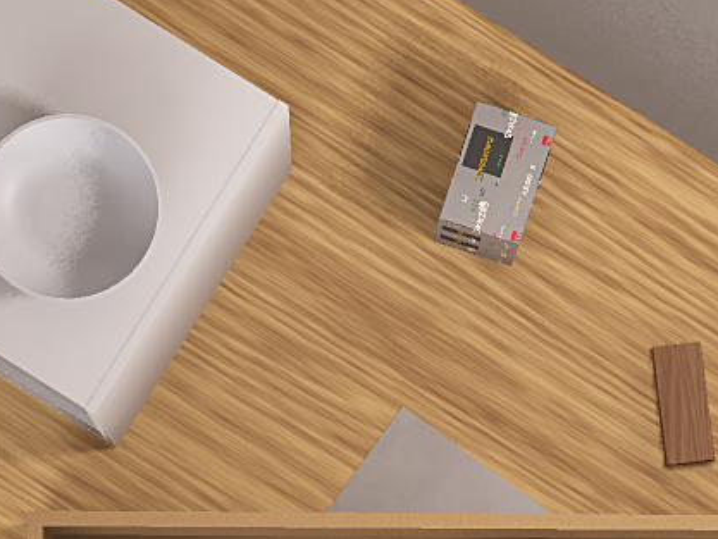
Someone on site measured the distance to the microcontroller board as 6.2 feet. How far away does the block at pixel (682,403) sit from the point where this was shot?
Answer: 15 feet
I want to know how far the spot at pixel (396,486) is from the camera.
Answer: 15.1 feet
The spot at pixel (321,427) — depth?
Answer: 15.1 feet
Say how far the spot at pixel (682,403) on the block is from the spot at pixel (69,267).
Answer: 2 feet
